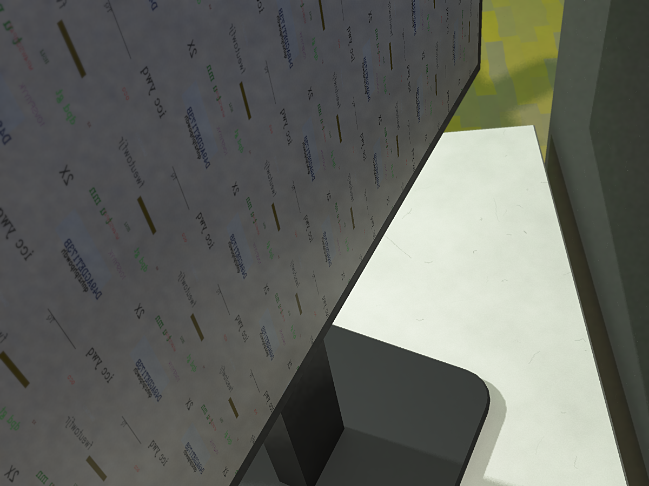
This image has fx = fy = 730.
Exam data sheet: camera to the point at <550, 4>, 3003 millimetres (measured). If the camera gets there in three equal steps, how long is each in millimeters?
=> 1001 millimetres
